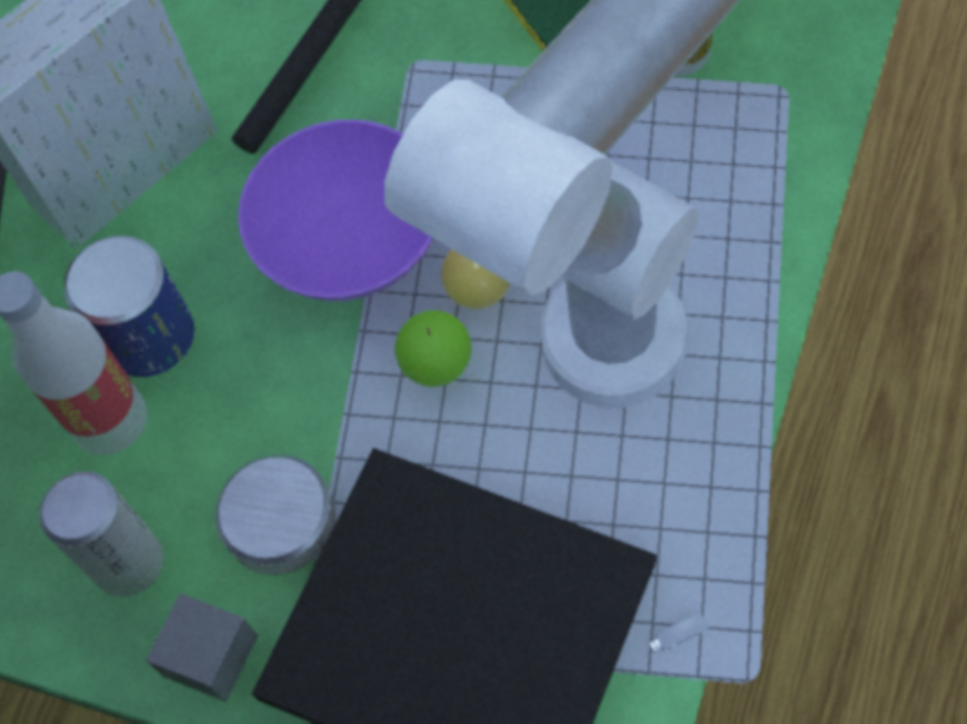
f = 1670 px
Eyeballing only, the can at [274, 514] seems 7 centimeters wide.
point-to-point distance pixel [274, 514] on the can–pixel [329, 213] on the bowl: 27 centimeters
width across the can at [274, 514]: 8 centimeters
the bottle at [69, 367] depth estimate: 118 centimeters
